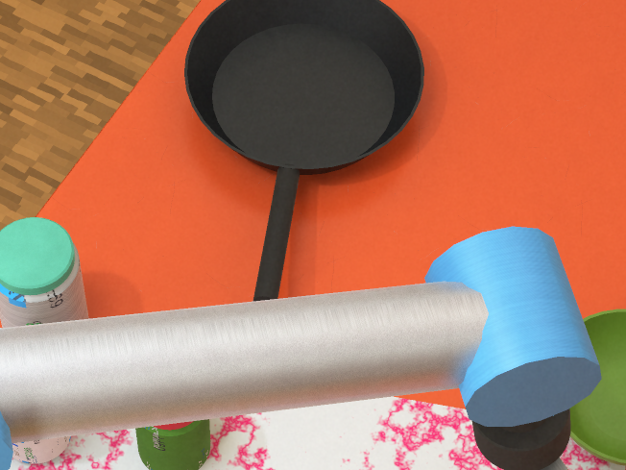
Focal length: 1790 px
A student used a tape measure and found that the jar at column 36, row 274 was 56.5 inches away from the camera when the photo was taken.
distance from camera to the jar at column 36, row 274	56.5 inches
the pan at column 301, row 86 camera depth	66.7 inches
